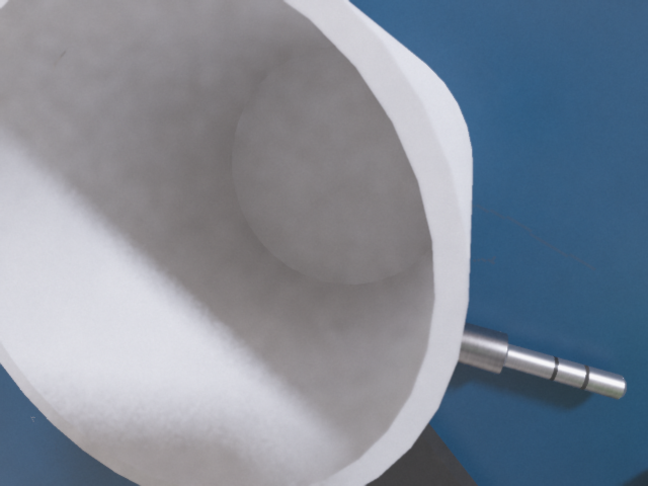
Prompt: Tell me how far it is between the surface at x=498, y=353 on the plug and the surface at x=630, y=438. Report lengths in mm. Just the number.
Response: 47

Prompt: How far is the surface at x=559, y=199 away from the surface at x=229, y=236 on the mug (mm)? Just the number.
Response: 88

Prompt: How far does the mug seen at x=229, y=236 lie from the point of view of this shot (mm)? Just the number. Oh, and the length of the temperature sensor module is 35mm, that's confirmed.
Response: 125

